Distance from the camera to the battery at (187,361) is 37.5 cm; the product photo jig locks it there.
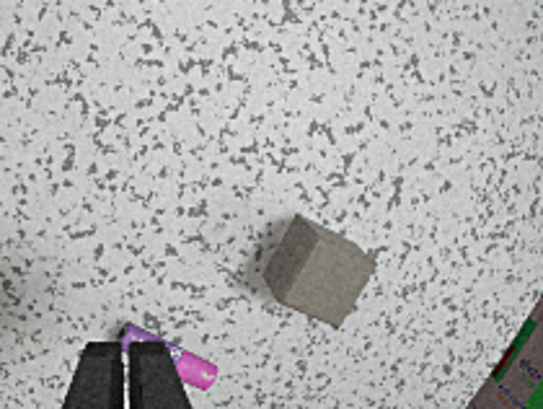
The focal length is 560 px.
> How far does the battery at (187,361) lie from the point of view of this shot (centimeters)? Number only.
37.5
